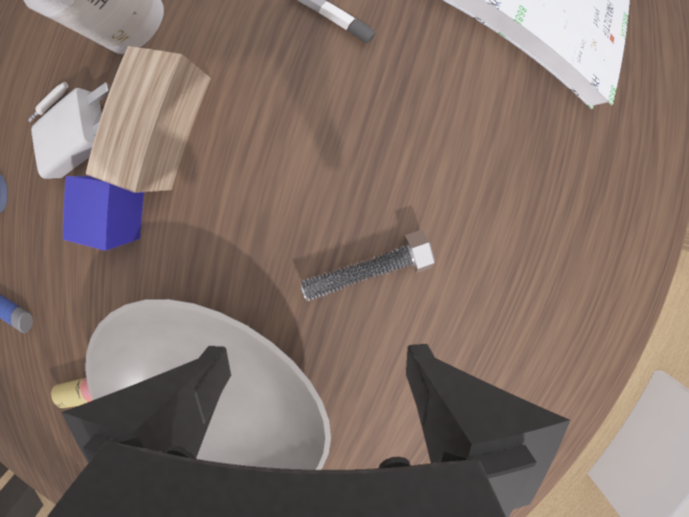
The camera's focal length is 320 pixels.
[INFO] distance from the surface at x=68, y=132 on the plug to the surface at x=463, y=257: 243 mm
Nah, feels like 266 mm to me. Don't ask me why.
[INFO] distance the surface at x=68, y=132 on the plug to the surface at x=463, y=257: 243 mm
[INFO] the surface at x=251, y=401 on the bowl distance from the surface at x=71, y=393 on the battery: 154 mm
